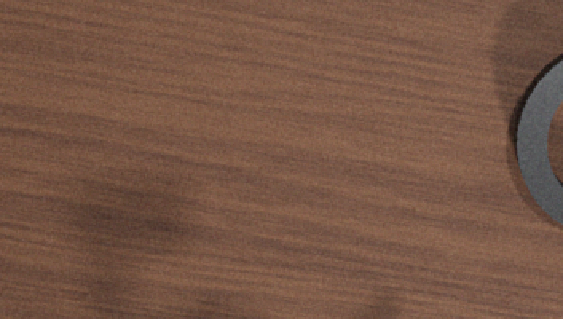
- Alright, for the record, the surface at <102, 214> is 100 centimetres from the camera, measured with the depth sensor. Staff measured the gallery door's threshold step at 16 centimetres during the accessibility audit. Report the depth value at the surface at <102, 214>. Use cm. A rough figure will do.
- 100 centimetres
